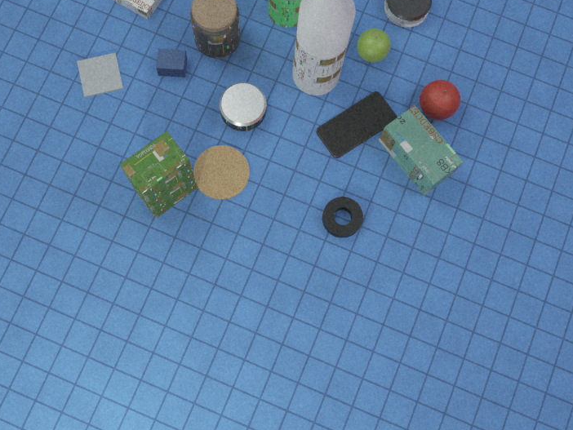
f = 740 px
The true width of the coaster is 9.9 cm.
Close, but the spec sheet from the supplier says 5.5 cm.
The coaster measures 5.5 cm across.
